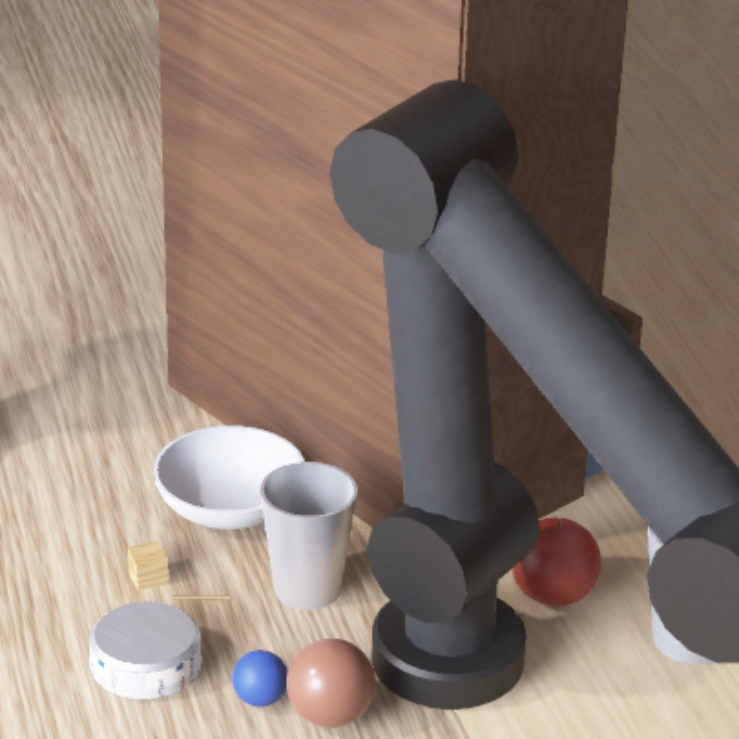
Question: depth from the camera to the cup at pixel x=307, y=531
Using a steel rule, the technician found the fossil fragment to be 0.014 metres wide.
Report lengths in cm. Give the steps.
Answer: Real span ≈ 6.4 cm
Opposite edges: (267, 535), (349, 535)
Span in the image = 349 - 267 = 82 px
Focal length ≈ 2460 px
Depth = focal length · real span / span in the image = 2460 · 6.4 / 82 = 192.0 cm
